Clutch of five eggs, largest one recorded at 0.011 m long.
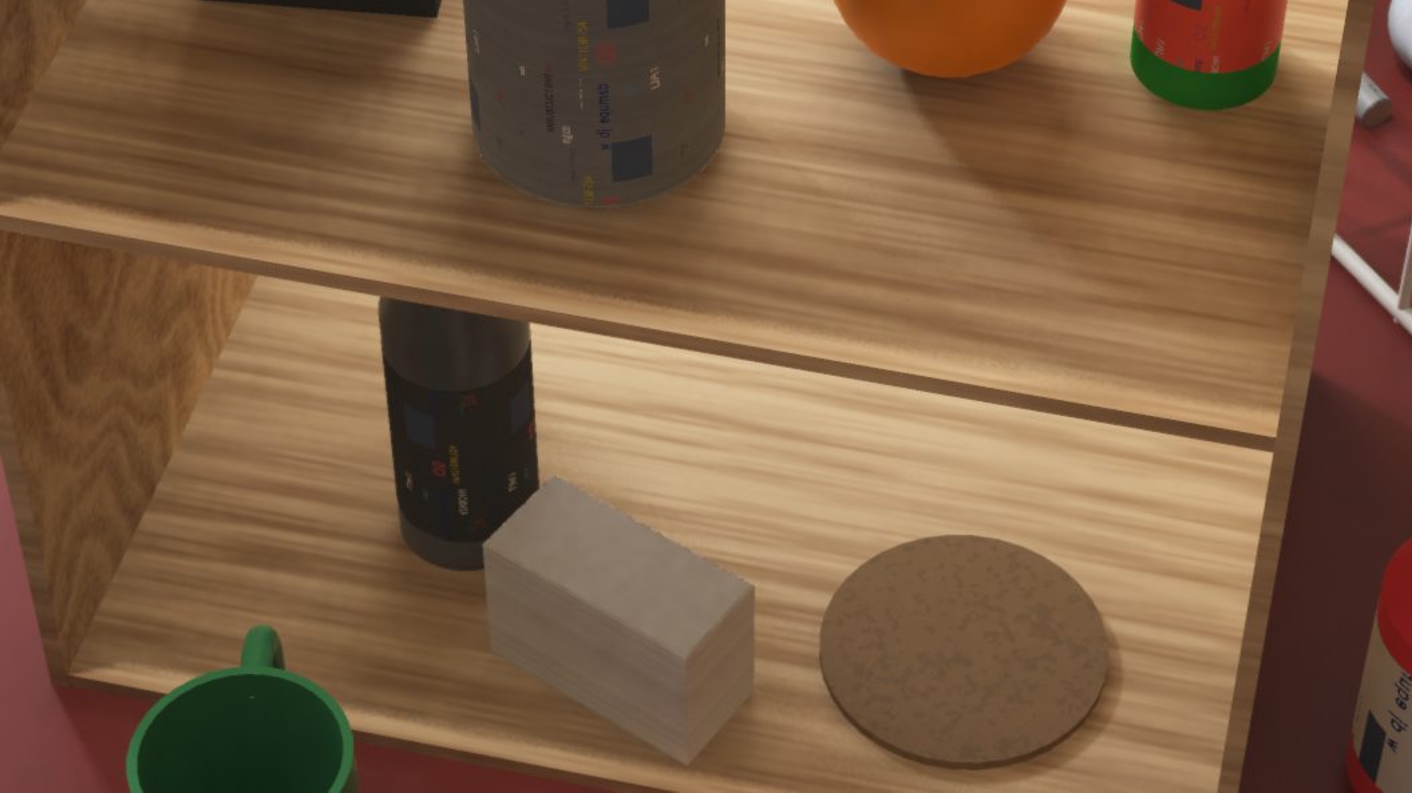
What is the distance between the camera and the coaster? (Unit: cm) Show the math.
Physical size ~ 9.5 cm
Opposite edges: (819, 652), (1107, 652)
Size in the image = 1107 - 819 = 288 px
Focal length ~ 3460 px
Distance = focal length * physical size / size in the image = 3460 * 9.5 / 288 = 114.1 cm
